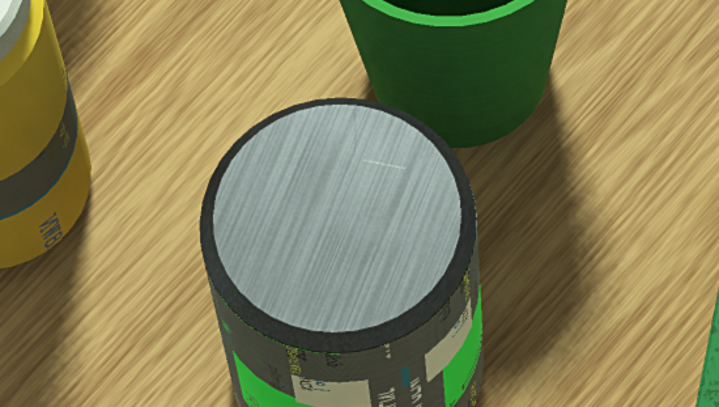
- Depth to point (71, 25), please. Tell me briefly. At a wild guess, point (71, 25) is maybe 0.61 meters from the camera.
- Close to 1.1 meters.
